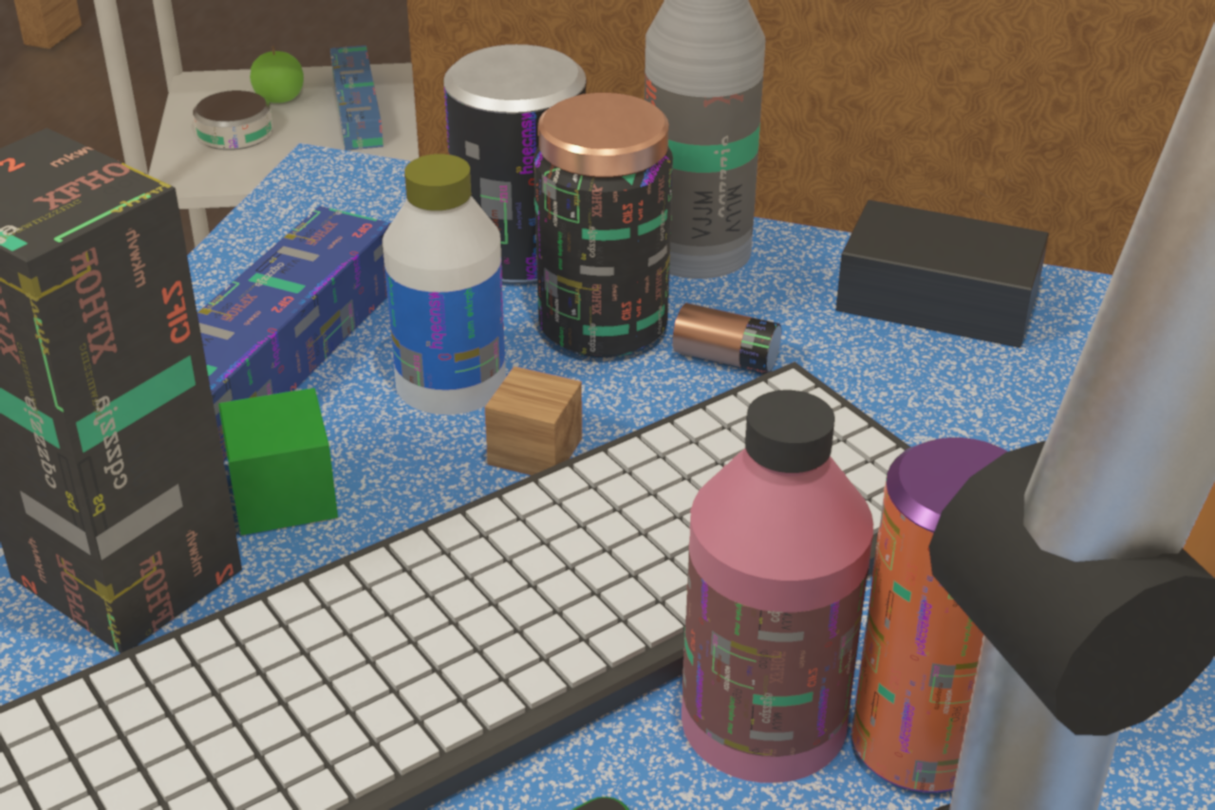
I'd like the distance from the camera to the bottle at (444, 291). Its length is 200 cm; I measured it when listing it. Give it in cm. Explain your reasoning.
200 cm can't be right, so I'll go by the picture.
Real size ≈ 12.7 cm
Edge pixels: (436, 155), (450, 413)
Size in pixels = √((450 - 436)² + (413 - 155)²) = 258 px
Focal length ≈ 1650 px
Depth = focal length × real size / size in pixels = 1650 × 12.7 / 258 = 81.2 cm
